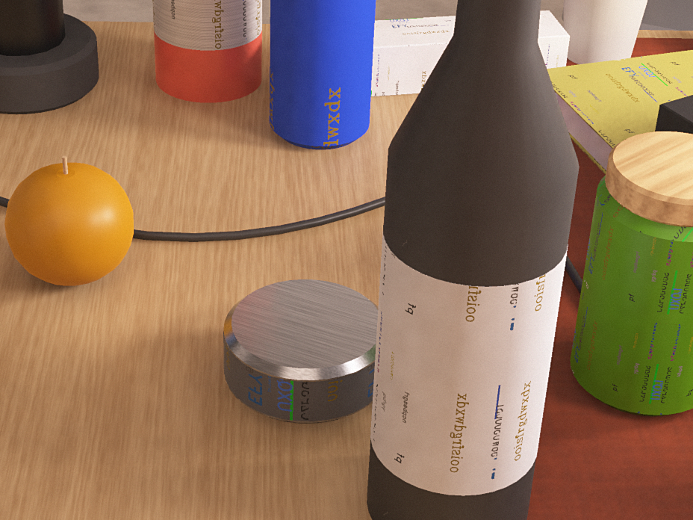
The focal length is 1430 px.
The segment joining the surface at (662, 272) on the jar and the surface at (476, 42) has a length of 19.9cm.
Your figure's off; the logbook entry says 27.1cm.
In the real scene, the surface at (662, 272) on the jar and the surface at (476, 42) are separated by 27.1cm, point to point.
